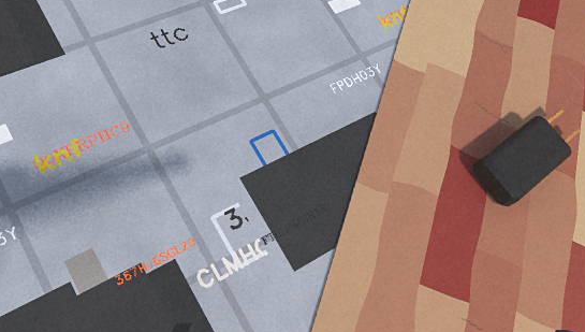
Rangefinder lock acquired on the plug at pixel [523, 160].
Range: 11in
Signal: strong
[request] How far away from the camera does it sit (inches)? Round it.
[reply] 11in
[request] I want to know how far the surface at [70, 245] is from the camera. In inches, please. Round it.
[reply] 9in
